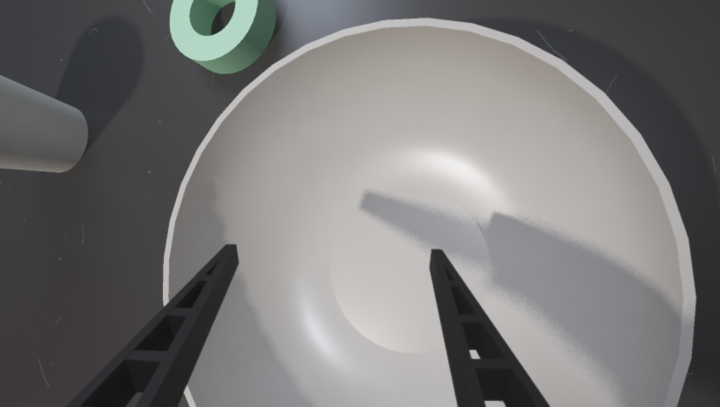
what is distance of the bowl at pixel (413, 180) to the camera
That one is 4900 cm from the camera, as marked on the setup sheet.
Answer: I think there's been a mix-up: it looks like 20.4 cm, not 4900 cm.
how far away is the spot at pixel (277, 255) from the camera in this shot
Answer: about 21.6 cm
